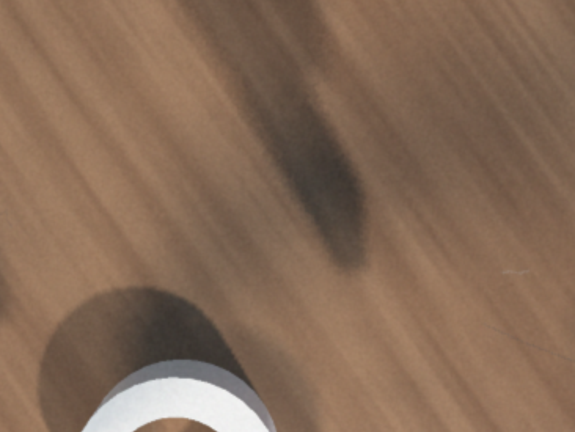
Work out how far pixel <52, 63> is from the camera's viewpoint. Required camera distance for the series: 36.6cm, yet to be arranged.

Depth: 19.7cm.

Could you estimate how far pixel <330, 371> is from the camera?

Maybe 20.4cm.

